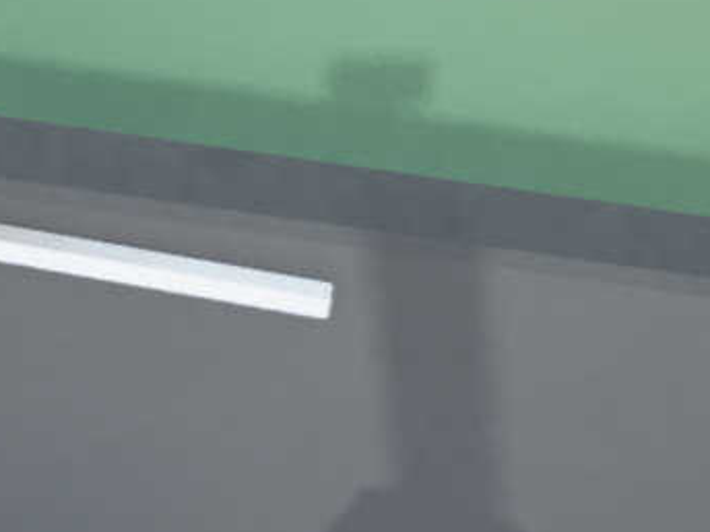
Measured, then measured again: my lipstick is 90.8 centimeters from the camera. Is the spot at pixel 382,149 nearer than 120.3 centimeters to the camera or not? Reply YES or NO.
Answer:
YES
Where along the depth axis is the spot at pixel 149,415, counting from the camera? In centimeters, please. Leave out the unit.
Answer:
16.2
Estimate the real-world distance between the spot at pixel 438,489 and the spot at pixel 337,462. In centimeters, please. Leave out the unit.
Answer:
1.6
